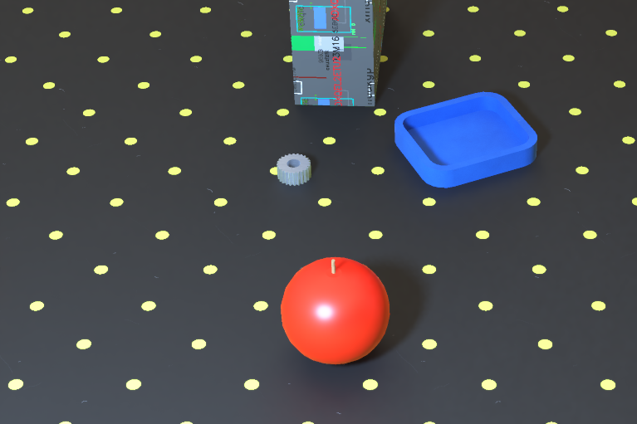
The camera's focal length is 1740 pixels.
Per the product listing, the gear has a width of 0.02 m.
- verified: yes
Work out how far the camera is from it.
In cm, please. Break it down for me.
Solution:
Actual span ≈ 2.0 cm (as stated)
Endpoints: (277, 169), (311, 169)
Apparent span = 311 − 277 = 34 px
Depth = focal length × actual span ÷ apparent span = 1740 × 2.0 ÷ 34 = 102.4 cm
